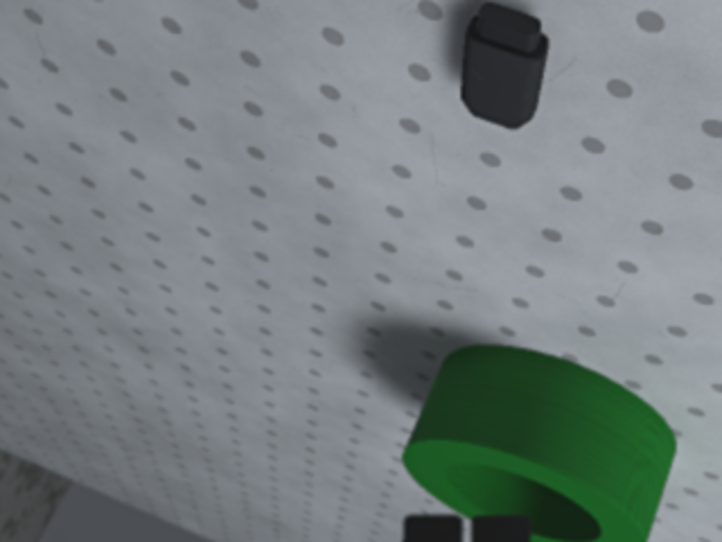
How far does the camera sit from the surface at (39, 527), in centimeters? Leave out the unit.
219.8
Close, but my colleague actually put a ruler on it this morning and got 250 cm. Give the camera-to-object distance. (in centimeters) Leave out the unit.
250
